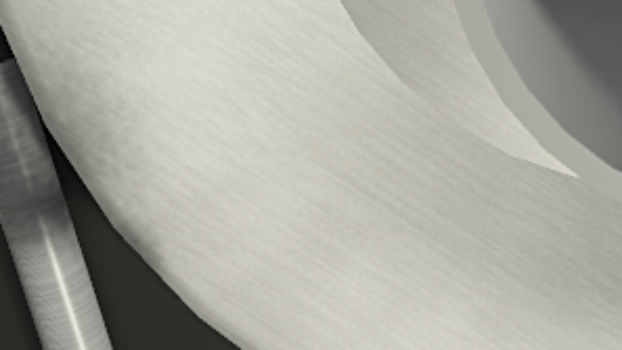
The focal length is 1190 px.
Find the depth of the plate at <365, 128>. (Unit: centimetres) 21 cm.
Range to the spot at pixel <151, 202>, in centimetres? 20 cm.
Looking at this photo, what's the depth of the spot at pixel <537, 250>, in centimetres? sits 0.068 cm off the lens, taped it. Roughly 21 cm. The 0.068 cm figure must have the wrong number or unit.
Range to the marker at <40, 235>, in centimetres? 21 cm.
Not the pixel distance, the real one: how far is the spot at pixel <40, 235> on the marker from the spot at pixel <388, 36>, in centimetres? 7 cm.
